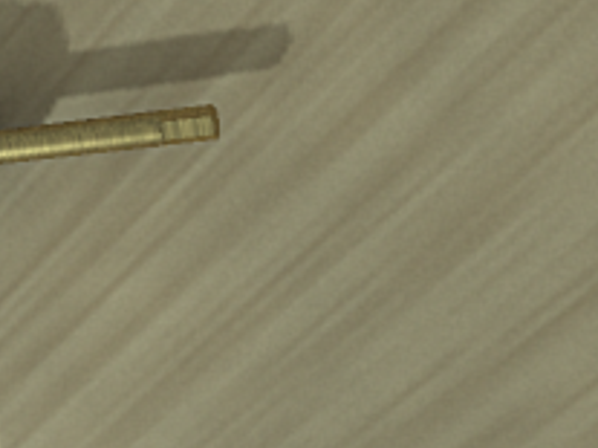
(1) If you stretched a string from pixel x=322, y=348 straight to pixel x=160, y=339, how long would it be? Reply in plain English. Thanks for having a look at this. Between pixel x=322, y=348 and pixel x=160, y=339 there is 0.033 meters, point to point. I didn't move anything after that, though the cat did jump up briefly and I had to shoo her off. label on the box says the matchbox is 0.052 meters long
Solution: I get 0.033 meters.
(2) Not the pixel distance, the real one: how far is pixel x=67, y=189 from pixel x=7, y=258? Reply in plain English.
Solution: It comes to 0.022 meters.
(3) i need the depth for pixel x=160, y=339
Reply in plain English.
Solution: The depth is 0.22 meters.
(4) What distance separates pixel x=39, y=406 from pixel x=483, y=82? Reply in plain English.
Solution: 0.116 meters
